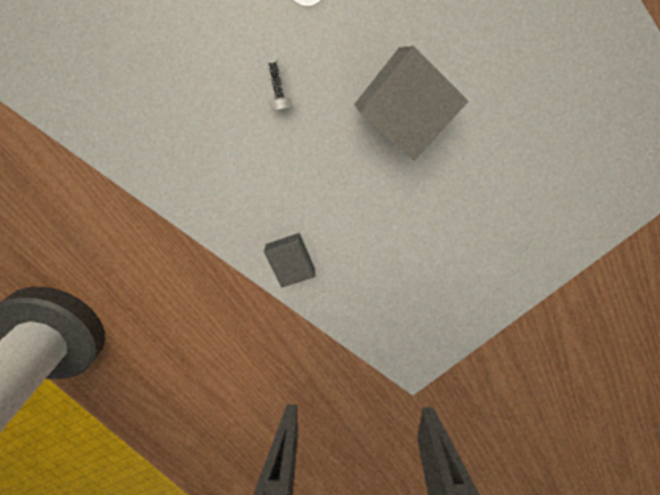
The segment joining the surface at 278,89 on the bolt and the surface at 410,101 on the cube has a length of 8.9 centimeters.
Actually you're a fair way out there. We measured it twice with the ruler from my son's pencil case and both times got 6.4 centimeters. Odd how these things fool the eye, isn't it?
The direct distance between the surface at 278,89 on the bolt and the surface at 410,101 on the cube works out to 6.4 centimeters.
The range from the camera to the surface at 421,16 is 18.1 centimeters.
